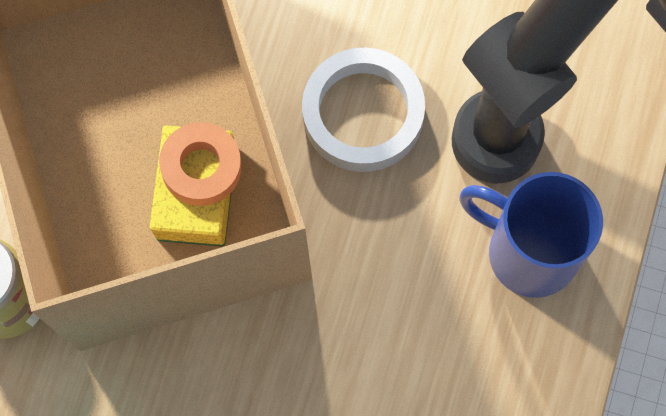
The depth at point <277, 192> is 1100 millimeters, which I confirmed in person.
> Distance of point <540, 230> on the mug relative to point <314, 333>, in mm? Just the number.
205
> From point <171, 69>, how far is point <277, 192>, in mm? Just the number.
144
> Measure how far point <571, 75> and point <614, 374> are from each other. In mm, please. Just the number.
1067
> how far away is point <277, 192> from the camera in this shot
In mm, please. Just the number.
1100
